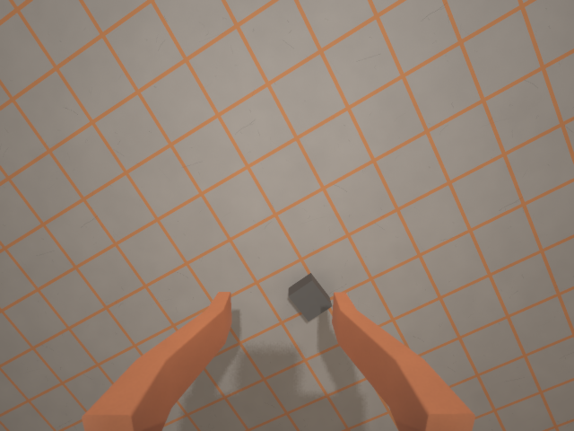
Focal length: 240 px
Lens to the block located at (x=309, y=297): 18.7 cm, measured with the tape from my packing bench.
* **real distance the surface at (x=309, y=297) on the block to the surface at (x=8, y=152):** 25.8 cm
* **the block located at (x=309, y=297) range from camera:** 18.7 cm
